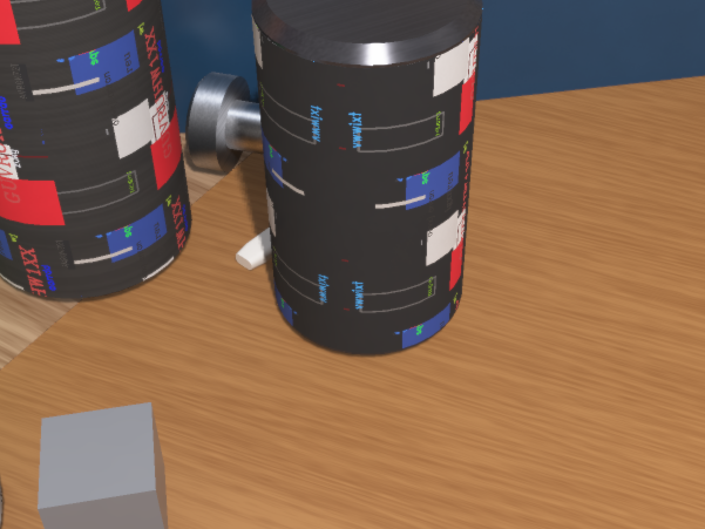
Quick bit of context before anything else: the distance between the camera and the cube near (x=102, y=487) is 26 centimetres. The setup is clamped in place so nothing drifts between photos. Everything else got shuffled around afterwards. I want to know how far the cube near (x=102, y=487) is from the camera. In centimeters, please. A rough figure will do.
26 centimetres
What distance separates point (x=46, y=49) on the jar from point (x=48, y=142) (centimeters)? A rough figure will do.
3 centimetres
